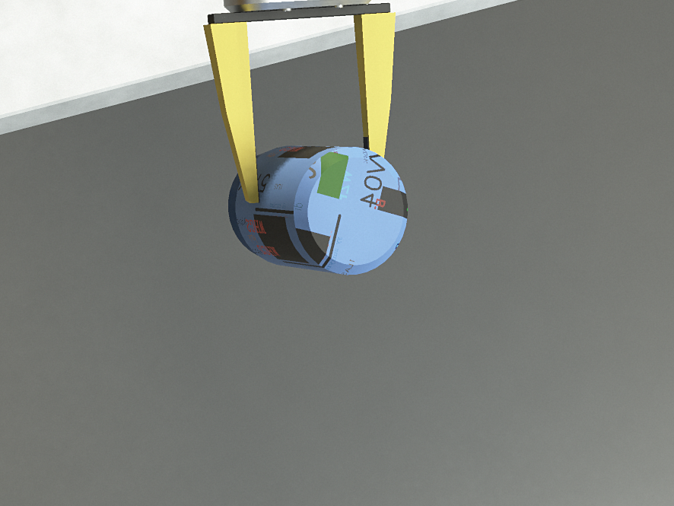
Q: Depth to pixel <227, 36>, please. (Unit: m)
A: That's 1.19 m.
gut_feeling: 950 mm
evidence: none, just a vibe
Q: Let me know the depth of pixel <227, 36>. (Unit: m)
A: It's 1.19 m away.
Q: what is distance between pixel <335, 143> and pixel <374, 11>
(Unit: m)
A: Looks like 1.407 m.
